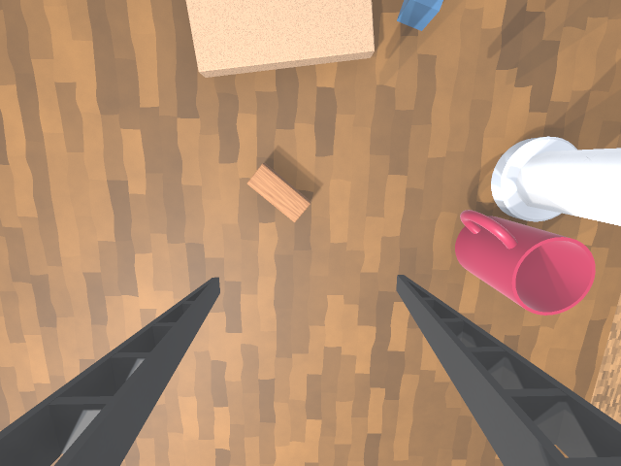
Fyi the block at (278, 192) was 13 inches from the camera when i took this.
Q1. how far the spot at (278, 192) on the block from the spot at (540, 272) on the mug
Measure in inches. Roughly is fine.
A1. 11

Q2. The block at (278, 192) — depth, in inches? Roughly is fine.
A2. 13

